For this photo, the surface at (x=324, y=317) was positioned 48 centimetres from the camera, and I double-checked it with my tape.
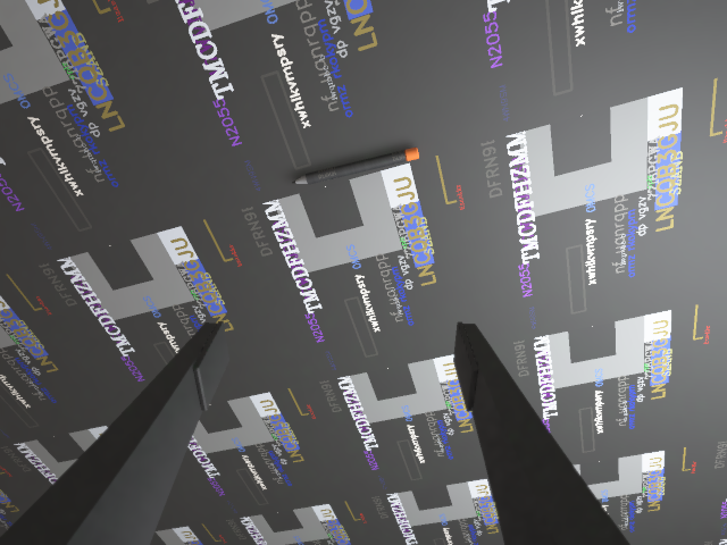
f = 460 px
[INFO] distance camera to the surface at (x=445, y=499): 63 centimetres.
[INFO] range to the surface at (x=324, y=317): 48 centimetres.
